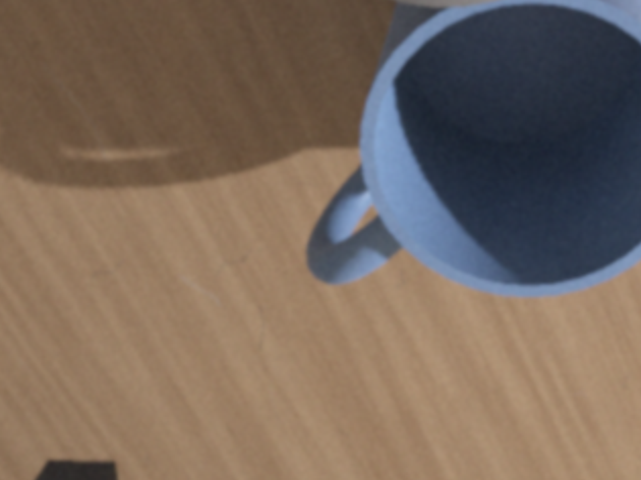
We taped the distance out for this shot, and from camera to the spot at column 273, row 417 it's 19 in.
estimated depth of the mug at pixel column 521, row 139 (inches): 15
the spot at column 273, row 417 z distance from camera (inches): 19
